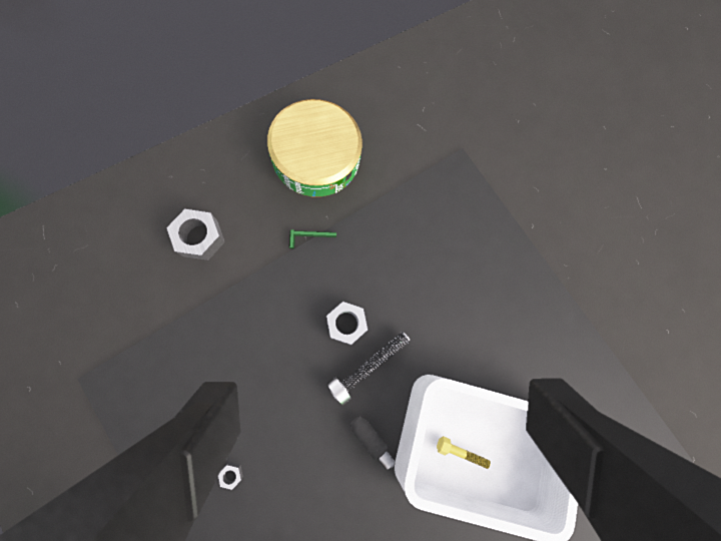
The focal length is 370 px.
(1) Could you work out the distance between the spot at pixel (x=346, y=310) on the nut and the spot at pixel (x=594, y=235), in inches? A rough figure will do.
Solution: In the real scene, the spot at pixel (x=346, y=310) on the nut and the spot at pixel (x=594, y=235) are separated by 10 in, point to point.
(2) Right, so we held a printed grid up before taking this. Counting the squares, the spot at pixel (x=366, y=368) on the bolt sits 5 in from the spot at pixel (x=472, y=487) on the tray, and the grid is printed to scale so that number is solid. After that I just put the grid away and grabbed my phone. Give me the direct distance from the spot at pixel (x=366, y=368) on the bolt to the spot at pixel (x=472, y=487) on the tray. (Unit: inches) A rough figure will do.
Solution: The distance from the spot at pixel (x=366, y=368) on the bolt to the spot at pixel (x=472, y=487) on the tray is 5 in.
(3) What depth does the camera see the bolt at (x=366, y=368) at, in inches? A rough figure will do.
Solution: Relative to the camera, the bolt at (x=366, y=368) sits at a depth of 12 in.
